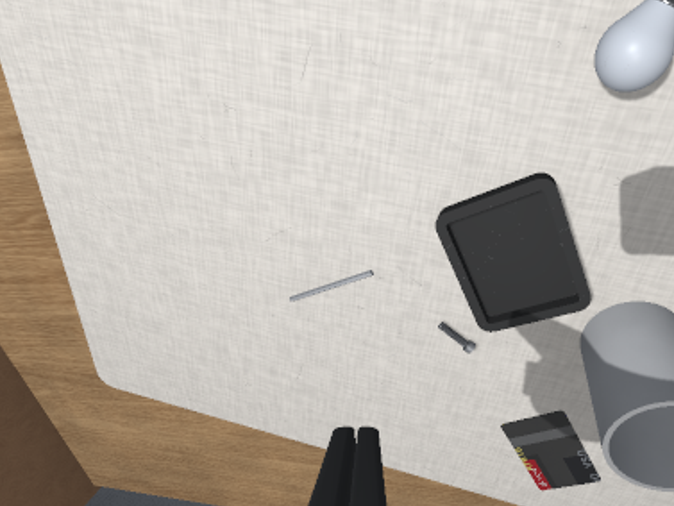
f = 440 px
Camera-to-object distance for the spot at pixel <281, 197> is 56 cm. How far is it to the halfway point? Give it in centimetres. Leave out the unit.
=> 28
